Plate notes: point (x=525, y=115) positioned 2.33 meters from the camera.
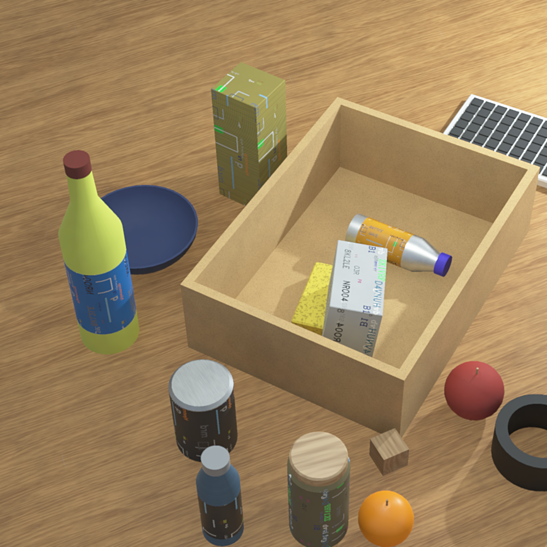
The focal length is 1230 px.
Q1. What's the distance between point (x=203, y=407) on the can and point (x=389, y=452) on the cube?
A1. ~0.28 meters.

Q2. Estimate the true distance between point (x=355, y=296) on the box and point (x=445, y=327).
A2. ~0.14 meters.

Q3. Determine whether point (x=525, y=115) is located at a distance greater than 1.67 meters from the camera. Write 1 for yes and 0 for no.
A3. 1

